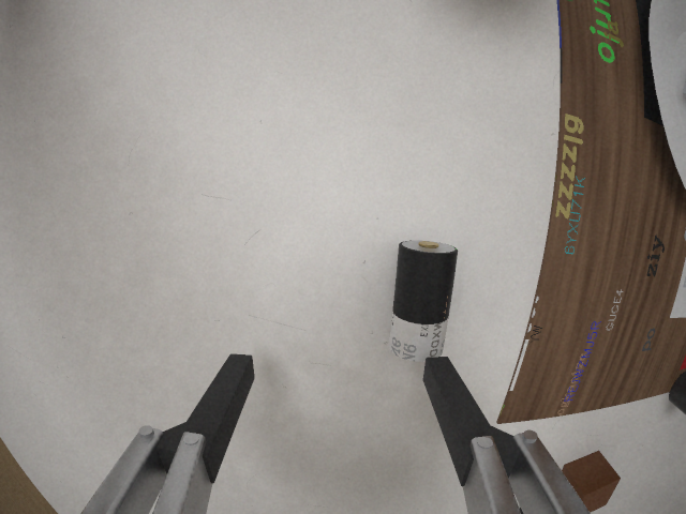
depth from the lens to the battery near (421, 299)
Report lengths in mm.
141

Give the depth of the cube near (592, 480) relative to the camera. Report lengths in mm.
181

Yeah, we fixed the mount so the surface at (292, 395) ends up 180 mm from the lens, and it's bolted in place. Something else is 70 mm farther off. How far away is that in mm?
250

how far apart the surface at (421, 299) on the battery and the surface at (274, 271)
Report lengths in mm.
69

